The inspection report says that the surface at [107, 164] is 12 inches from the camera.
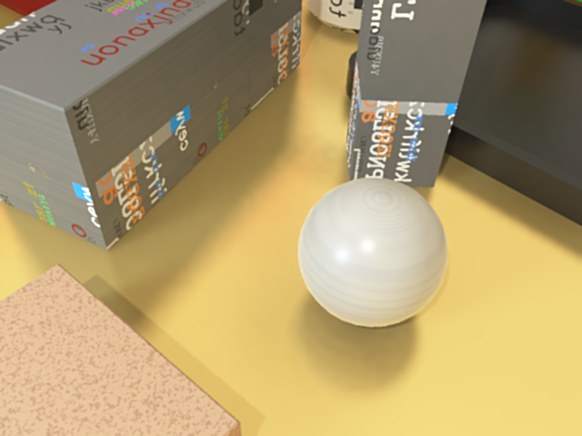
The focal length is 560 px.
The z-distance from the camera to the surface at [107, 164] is 12 inches.
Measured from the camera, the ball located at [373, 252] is 10 inches away.
